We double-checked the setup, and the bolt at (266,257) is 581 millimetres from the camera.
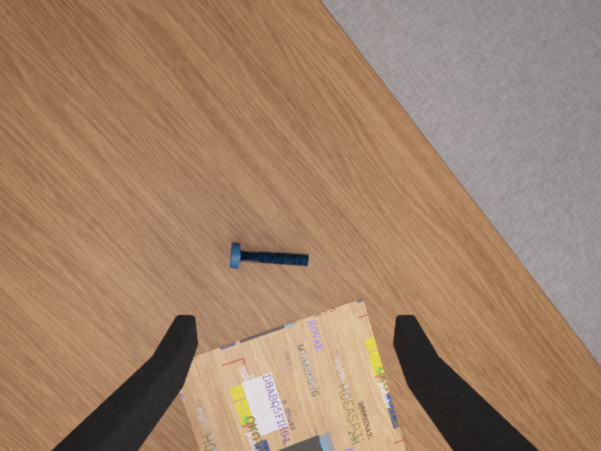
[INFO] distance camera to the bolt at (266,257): 581 millimetres.
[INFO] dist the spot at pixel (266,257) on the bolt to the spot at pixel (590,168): 2077 millimetres.
